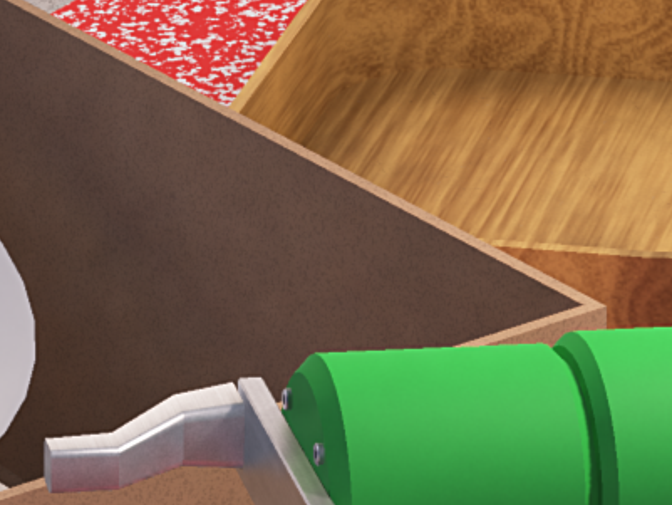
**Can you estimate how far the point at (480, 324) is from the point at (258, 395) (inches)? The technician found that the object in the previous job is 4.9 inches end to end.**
about 7 inches

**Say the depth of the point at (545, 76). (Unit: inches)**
about 71 inches

